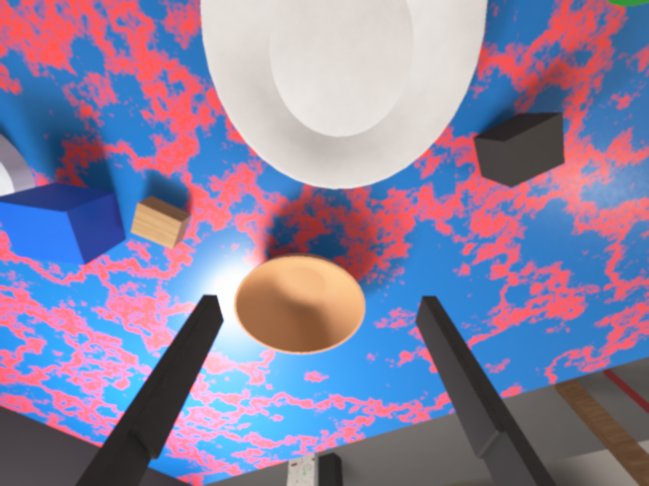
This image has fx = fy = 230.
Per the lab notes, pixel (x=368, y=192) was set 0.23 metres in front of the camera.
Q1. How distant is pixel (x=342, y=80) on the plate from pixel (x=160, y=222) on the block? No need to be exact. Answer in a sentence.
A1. Measured point to point, pixel (x=160, y=222) on the block and pixel (x=342, y=80) on the plate are 0.2 metres apart.

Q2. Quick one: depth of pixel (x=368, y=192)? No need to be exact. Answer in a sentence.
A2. Seen from the camera, pixel (x=368, y=192) lies at a depth of 0.23 metres.

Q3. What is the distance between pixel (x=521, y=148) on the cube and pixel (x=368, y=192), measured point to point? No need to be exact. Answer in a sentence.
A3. The straight-line distance between pixel (x=521, y=148) on the cube and pixel (x=368, y=192) is 0.12 metres.

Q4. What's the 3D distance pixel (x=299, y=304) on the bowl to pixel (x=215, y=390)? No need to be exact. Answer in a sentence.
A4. The straight-line distance between pixel (x=299, y=304) on the bowl and pixel (x=215, y=390) is 0.24 metres.

